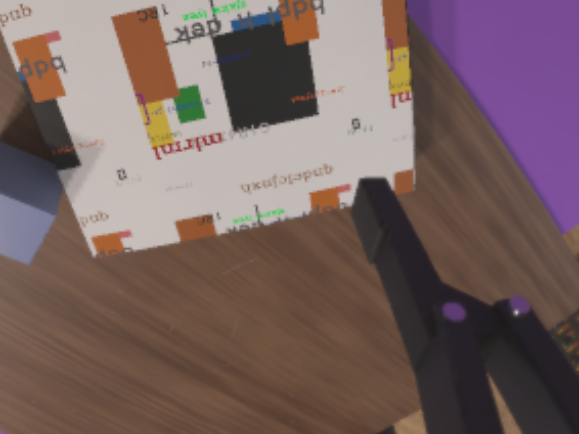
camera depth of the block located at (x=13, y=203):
9.4 inches
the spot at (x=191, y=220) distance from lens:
11.1 inches
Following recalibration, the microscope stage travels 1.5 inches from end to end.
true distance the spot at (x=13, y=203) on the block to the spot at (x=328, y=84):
5.2 inches
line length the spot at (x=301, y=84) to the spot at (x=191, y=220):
3.1 inches
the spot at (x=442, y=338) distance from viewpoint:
4.6 inches
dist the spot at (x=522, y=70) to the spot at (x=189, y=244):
7 inches
